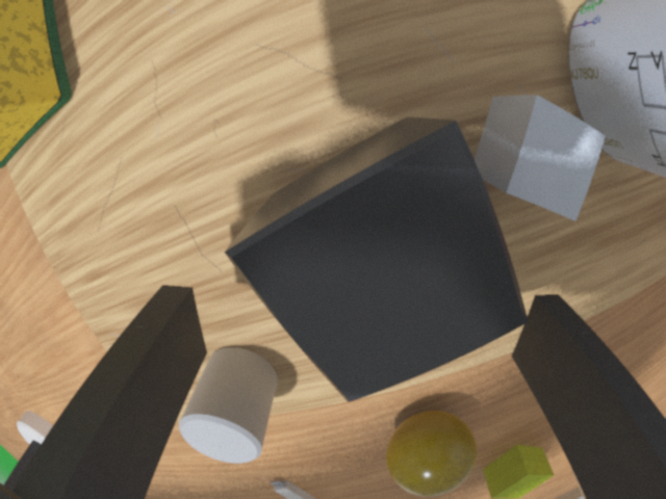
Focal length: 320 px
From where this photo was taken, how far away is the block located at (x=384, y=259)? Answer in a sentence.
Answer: It's 0.056 meters away.
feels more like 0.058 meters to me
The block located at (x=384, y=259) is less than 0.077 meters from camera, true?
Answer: yes
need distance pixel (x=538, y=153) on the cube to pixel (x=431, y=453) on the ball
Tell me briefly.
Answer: 0.116 meters or so.
